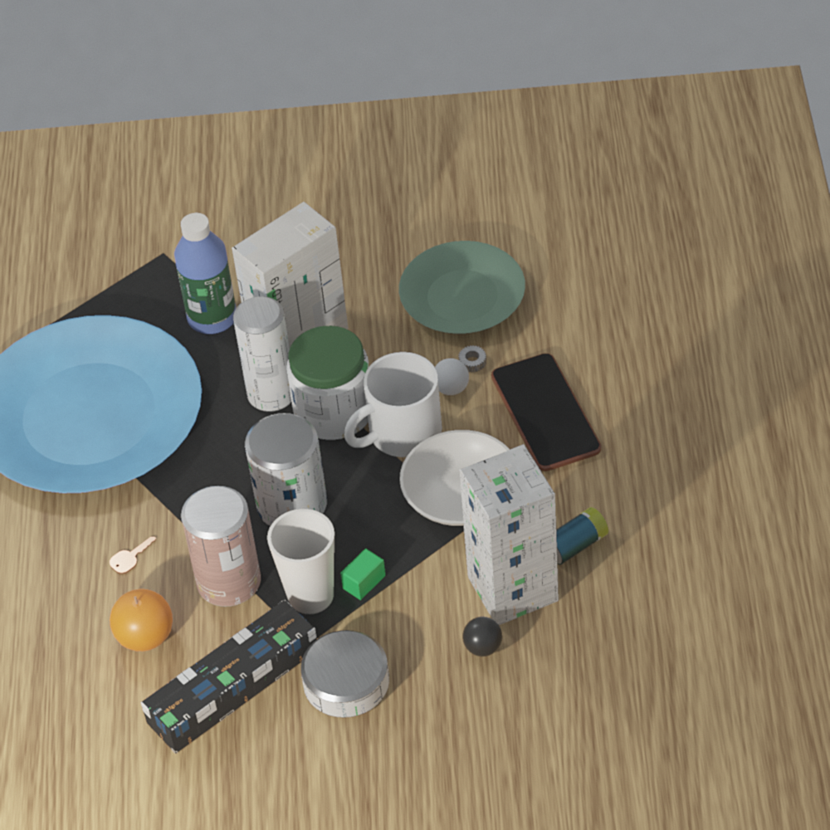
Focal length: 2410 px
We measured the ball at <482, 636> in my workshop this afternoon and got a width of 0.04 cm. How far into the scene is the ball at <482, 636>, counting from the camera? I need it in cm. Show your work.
0.04 cm can't be right, so I'll go by the picture.
Actual span ~ 3.8 cm
Endpoints: (462, 636), (501, 636)
Apparent span = 501 - 462 = 39 px
Distance = focal length * actual span / apparent span = 2410 * 3.8 / 39 = 234.8 cm
